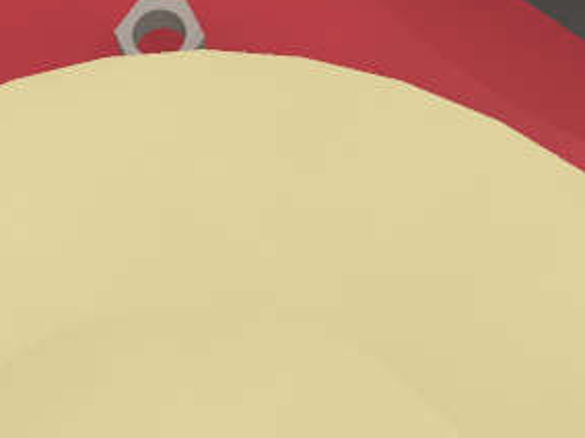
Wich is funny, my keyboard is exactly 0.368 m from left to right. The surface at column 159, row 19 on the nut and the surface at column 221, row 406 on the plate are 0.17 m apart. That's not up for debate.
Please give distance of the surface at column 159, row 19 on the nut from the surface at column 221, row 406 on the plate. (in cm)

17 cm

